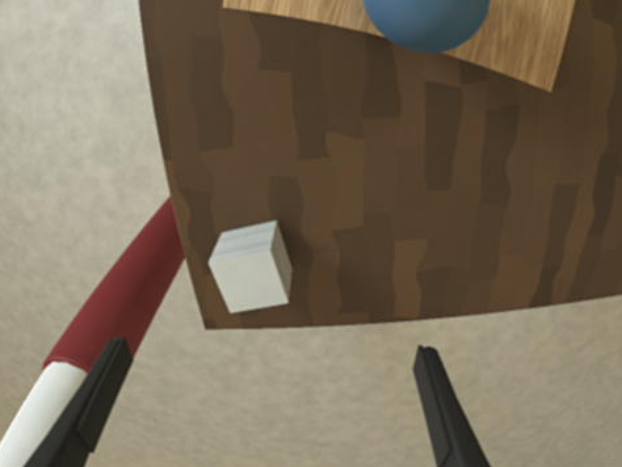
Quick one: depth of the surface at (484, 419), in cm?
175 cm
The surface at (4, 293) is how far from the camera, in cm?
144.6 cm
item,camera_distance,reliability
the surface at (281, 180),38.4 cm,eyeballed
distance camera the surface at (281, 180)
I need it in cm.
27.2 cm
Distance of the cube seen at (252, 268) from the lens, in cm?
25.5 cm
